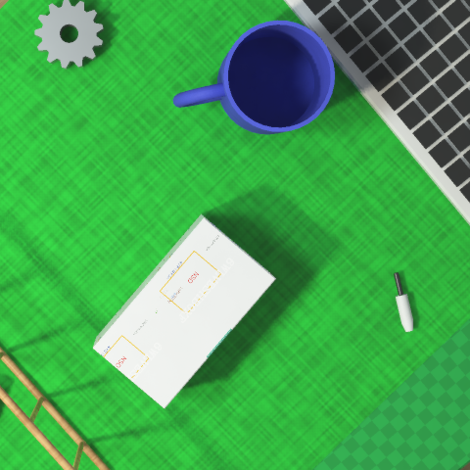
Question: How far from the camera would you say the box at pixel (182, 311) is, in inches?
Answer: Around 44.2 in.

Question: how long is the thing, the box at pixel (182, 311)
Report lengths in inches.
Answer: Estimated 5 in.

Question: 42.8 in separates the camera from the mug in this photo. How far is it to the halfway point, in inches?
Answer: That would be 21.4 in.

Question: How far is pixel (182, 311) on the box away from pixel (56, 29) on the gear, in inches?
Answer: Straight line: 8.6 in.

